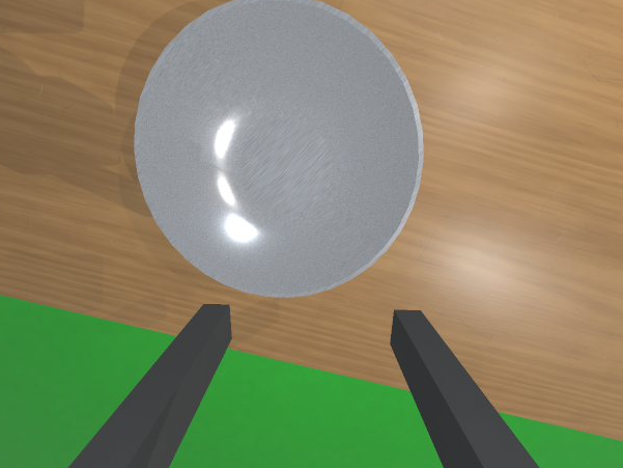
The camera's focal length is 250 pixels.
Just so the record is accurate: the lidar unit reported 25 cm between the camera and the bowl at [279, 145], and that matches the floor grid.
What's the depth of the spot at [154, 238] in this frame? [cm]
28cm.

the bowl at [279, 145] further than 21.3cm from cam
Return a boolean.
True

